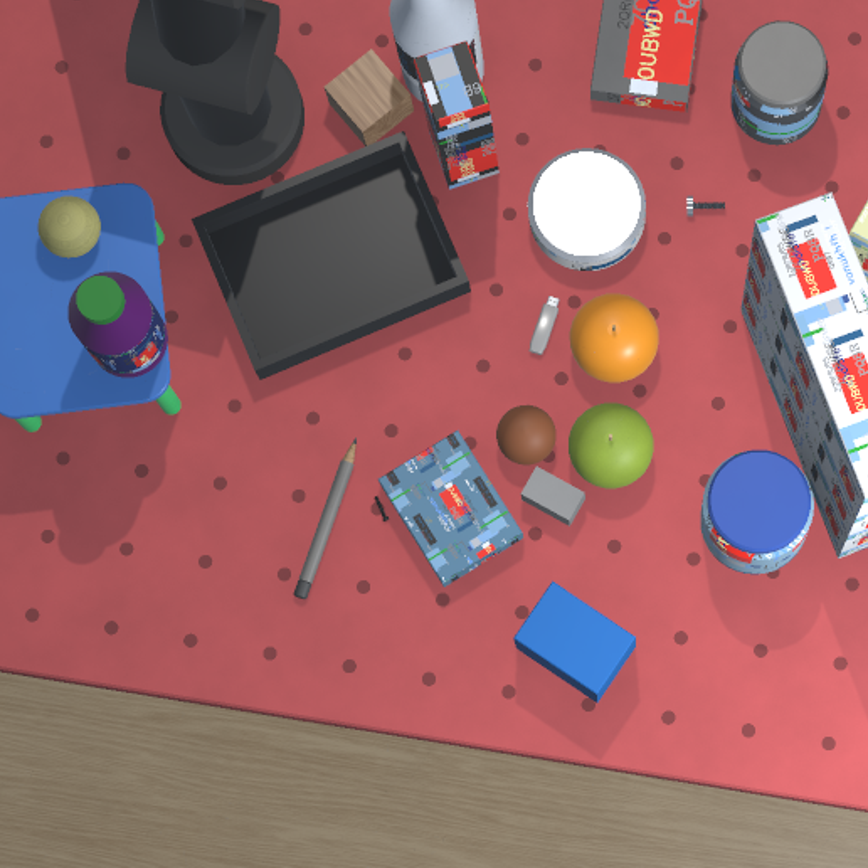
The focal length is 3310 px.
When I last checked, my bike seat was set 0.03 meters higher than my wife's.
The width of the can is 0.08 meters.
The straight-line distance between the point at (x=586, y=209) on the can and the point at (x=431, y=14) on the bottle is 0.21 meters.
